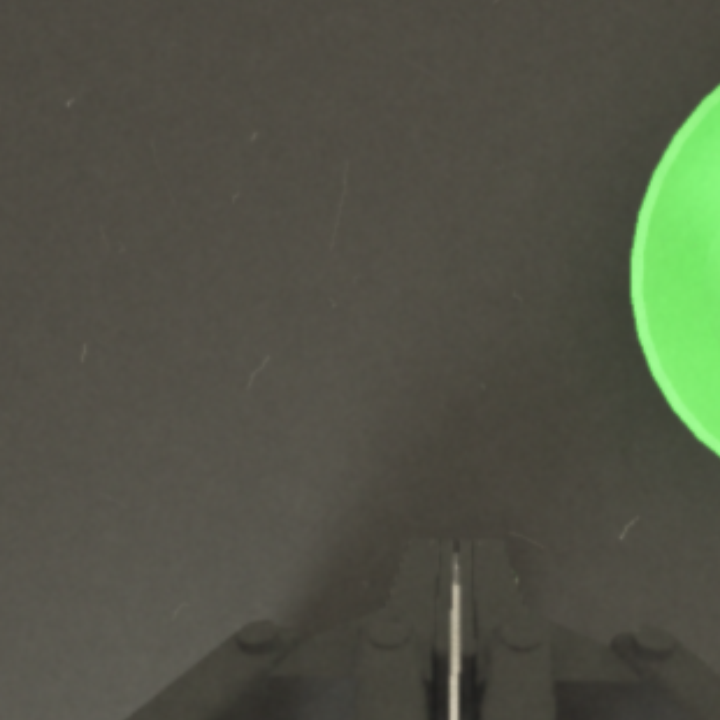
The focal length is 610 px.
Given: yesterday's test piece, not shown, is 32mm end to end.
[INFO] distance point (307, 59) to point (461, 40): 54mm
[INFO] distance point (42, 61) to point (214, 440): 149mm
